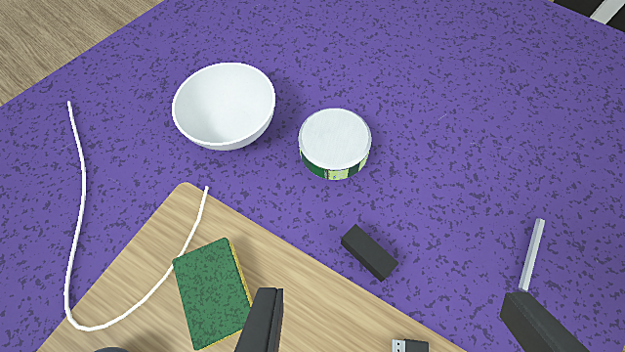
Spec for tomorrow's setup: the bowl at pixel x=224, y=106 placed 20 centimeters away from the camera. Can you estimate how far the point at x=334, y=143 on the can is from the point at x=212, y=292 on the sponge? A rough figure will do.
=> around 20 centimeters
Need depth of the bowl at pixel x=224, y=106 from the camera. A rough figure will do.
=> around 43 centimeters
